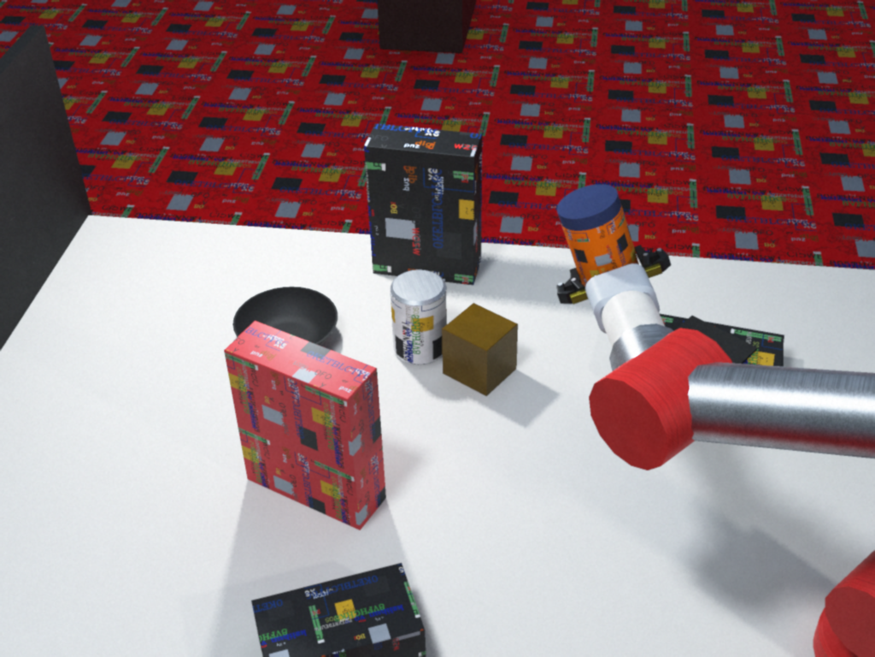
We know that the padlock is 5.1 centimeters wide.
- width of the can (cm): 7.2
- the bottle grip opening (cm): 6.4
